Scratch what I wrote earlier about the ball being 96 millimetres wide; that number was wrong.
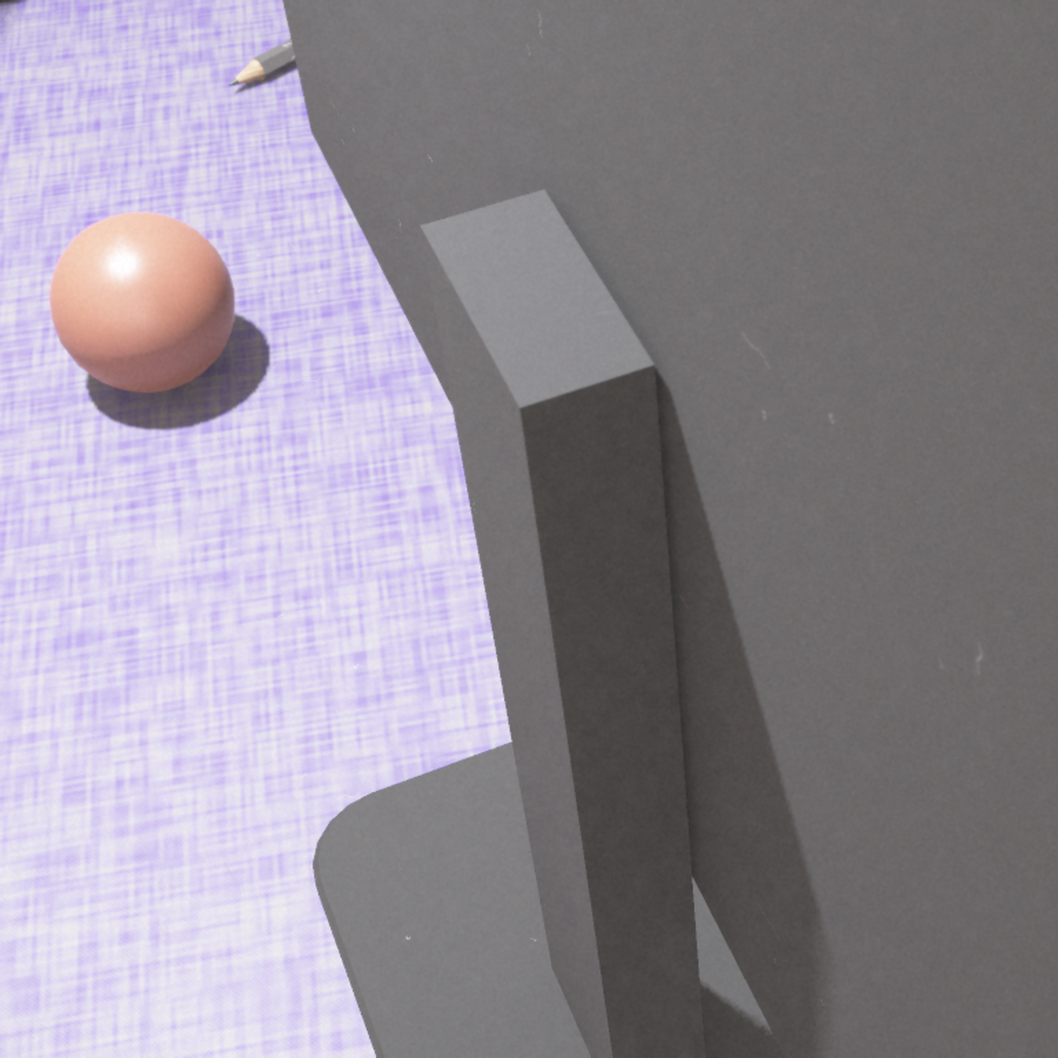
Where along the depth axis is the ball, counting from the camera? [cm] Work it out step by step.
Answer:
True span ≈ 6.5 cm
Opposite edges: (77, 236), (207, 367)
Span in the image = √((207 - 77)² + (367 - 236)²) = 185 px
Focal length ≈ 2000 px
Distance = focal length · true span / span in the image = 2000 · 6.5 / 185 = 70.3 cm
